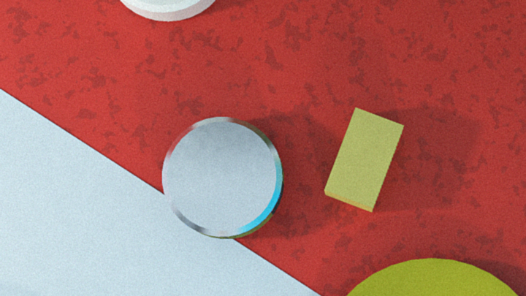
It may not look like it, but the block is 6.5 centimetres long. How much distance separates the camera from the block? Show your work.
Physical size ≈ 6.5 cm (your figure)
Edge pixels: (347, 203), (379, 116)
Size in pixels = √((379 − 347)² + (203 − 116)²) = 93 px
Focal length ≈ 1230 px
Distance from the camera = focal length × physical size / size in pixels = 1230 × 6.5 / 93 = 86.0 cm
